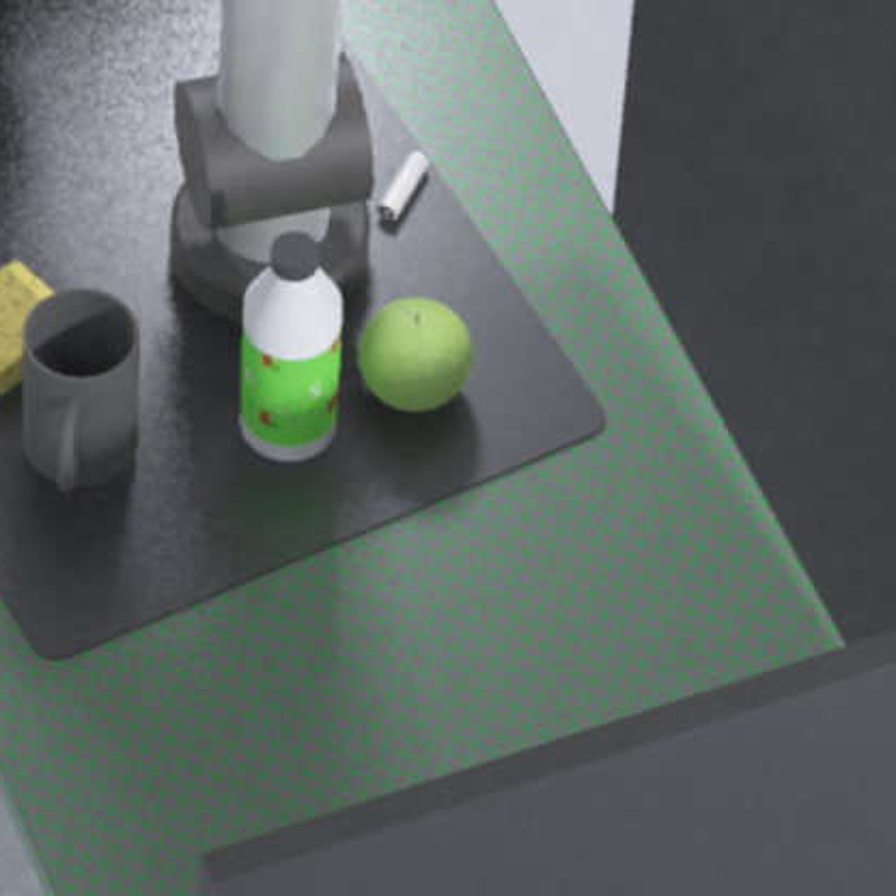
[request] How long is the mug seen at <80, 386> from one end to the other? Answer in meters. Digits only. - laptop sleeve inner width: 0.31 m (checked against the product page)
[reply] 0.13
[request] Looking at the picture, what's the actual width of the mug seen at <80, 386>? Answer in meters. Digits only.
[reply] 0.07
